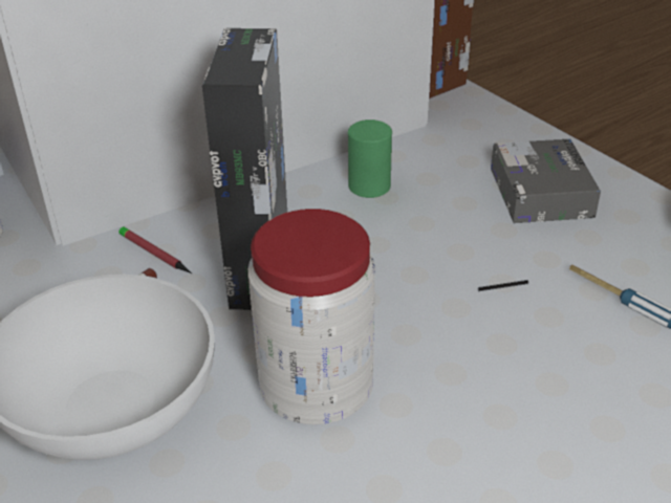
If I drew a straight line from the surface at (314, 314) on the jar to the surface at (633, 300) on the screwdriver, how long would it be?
Approximately 10.6 inches.

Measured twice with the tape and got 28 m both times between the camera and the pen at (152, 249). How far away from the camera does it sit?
It looks closer to 28 inches, so I'd double-check that 28 m.

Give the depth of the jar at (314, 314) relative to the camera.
Approximately 20.1 inches.

